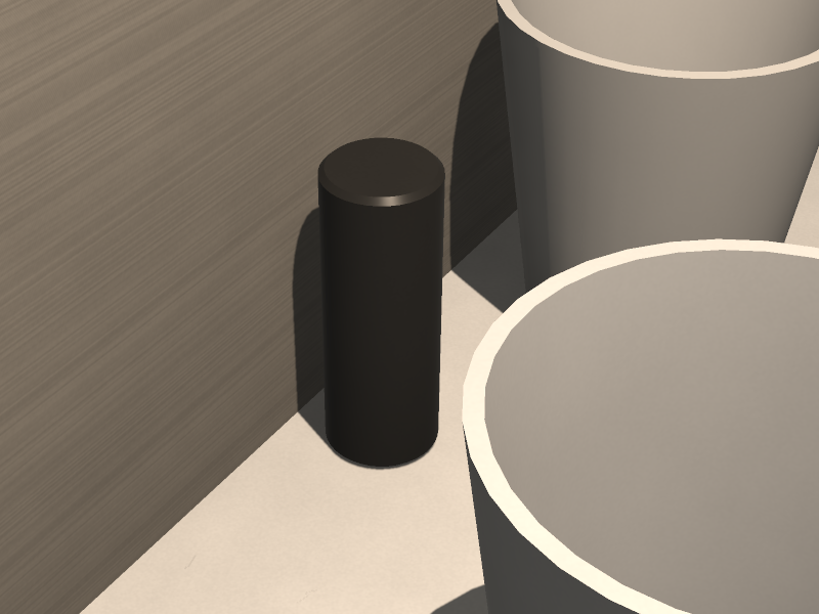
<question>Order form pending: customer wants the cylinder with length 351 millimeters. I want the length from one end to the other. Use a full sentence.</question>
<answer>Along its longest axis, the cylinder measures 73 millimeters.</answer>
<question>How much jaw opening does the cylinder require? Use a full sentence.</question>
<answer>The cylinder measures 25 millimeters across.</answer>
